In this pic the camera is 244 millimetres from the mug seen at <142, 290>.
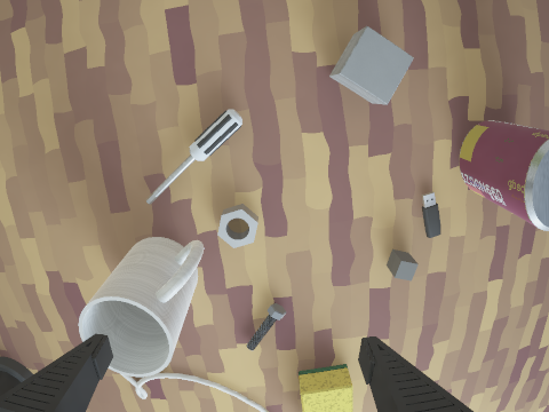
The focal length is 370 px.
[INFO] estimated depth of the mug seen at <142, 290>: 244 millimetres.
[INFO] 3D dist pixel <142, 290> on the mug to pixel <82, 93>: 187 millimetres.
